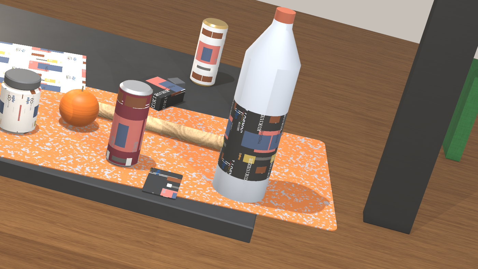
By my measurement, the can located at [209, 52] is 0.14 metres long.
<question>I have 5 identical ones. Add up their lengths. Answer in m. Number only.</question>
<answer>0.7</answer>
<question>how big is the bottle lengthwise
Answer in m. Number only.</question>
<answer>0.32</answer>
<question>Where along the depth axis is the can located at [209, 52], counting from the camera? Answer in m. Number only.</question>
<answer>1.83</answer>
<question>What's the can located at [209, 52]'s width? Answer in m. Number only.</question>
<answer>0.05</answer>
